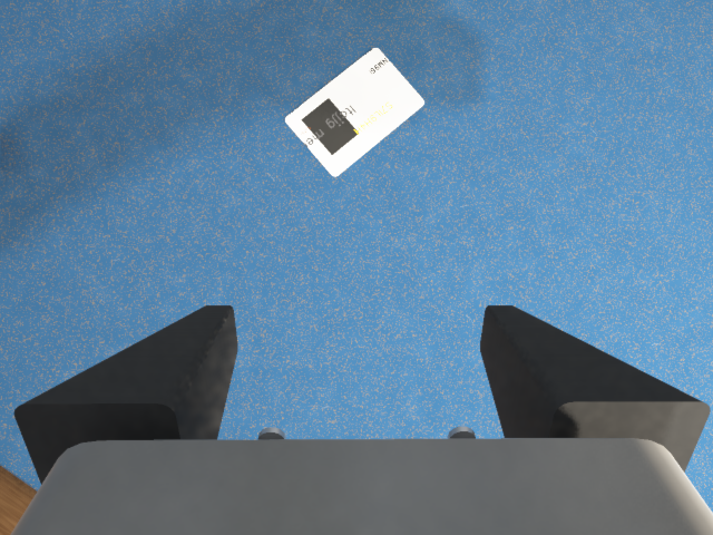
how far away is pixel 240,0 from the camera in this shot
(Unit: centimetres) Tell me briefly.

Estimated at 36.5 centimetres.

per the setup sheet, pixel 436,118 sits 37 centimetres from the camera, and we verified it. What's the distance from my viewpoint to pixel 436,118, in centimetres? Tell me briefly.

I'll go with the given 37 centimetres.

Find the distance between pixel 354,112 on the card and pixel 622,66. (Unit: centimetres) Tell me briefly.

I get 20.5 centimetres.

